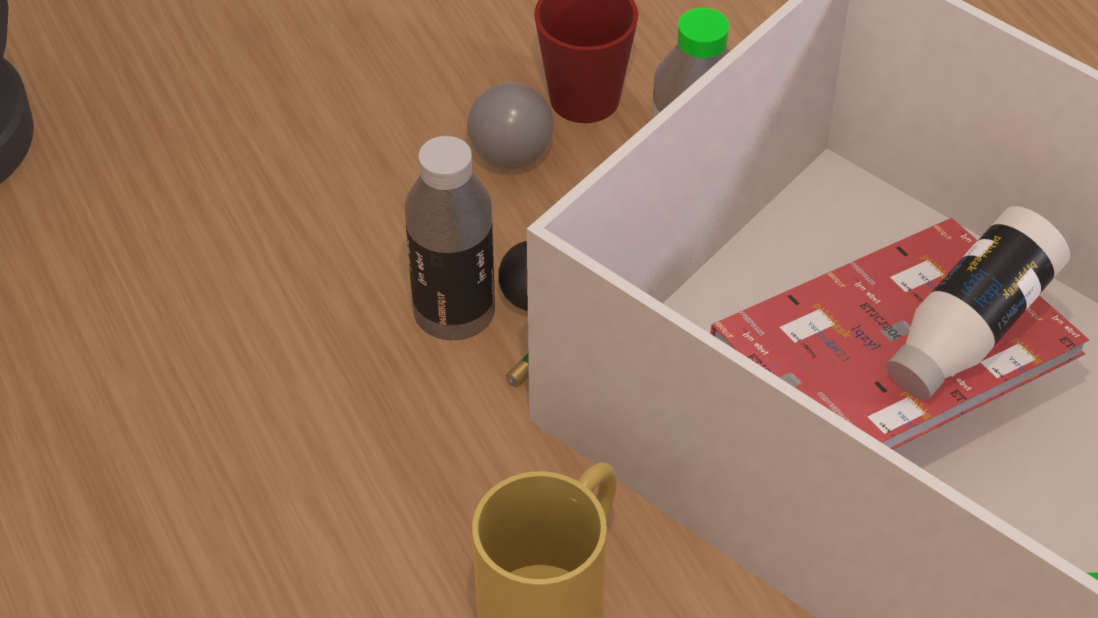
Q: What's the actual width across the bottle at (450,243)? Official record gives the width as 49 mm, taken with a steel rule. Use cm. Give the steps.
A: True size = 4.9 cm (given)
Answer: 4.9 cm
